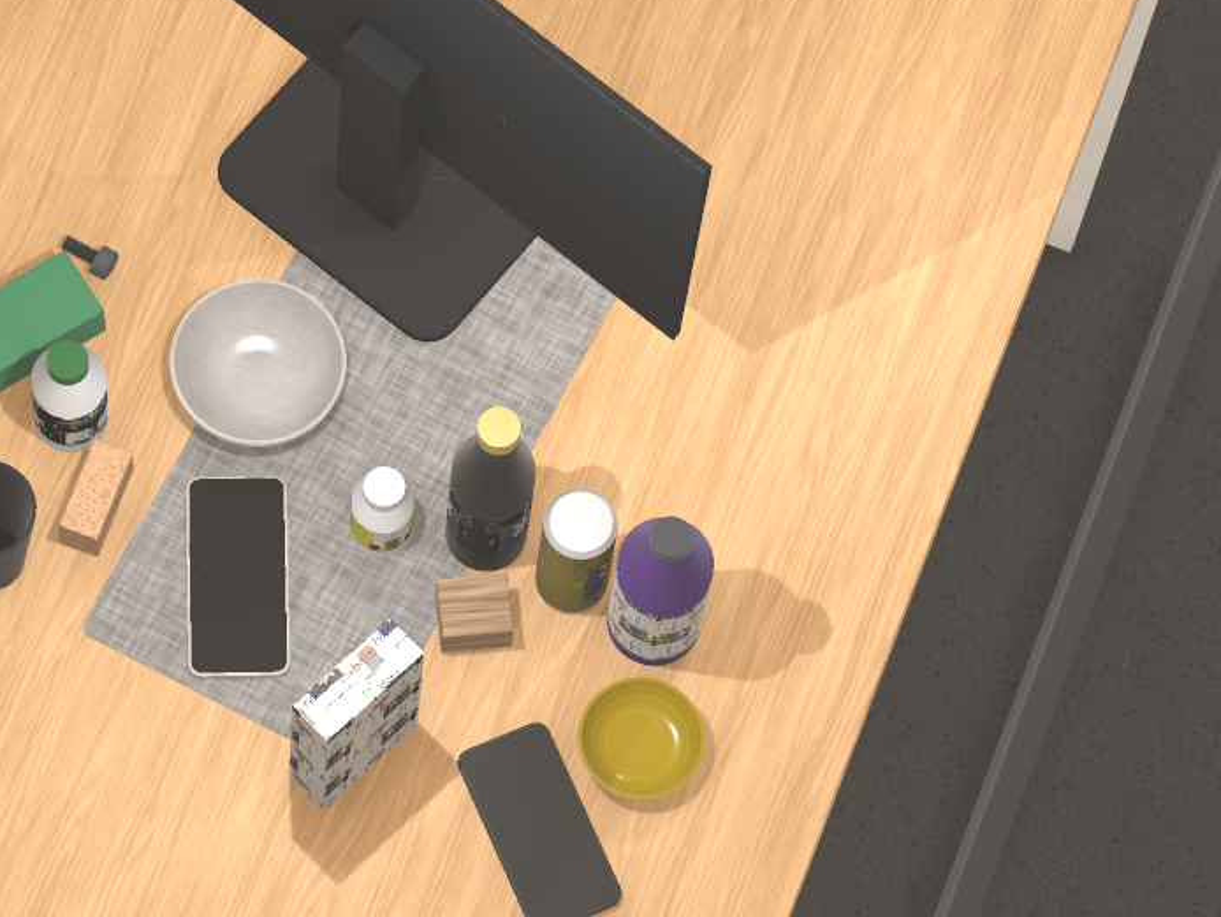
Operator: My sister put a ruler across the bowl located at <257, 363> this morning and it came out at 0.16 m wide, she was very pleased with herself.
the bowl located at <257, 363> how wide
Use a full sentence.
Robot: The physical width of the bowl located at <257, 363> comes out to 0.16 m.
